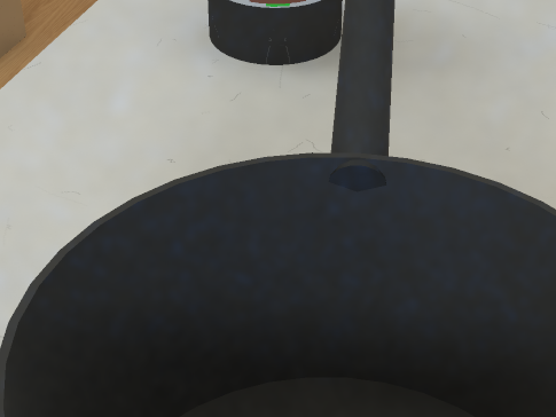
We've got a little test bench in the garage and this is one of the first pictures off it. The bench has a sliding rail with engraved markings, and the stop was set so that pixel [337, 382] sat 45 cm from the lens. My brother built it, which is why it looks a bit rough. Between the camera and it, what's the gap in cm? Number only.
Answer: 45
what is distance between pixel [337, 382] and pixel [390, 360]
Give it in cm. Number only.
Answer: 2.5
